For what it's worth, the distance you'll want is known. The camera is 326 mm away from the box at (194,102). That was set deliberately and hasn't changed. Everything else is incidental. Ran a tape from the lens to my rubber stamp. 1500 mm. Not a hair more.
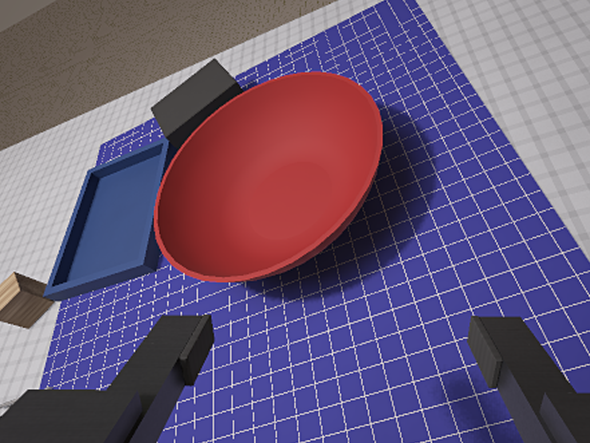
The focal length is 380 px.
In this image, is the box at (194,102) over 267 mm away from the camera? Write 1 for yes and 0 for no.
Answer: 1
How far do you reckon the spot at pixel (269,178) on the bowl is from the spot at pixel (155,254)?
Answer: approximately 106 mm
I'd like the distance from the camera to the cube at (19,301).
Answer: approximately 322 mm
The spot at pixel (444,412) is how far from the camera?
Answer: approximately 161 mm
